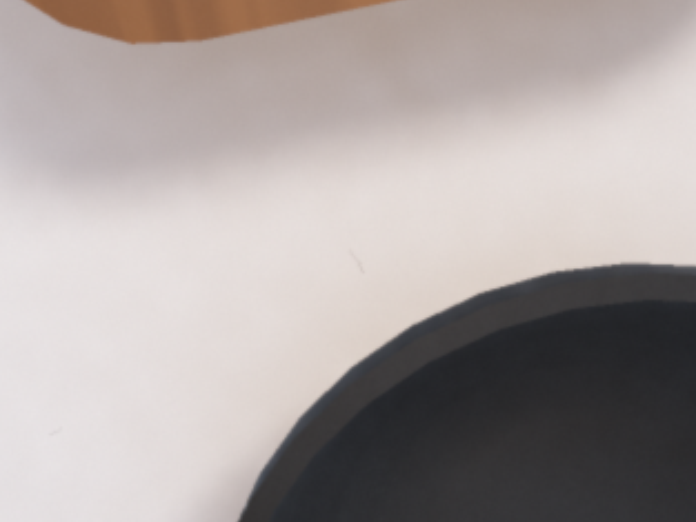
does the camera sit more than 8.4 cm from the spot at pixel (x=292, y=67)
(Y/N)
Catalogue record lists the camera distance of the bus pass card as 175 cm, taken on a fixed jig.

Y.

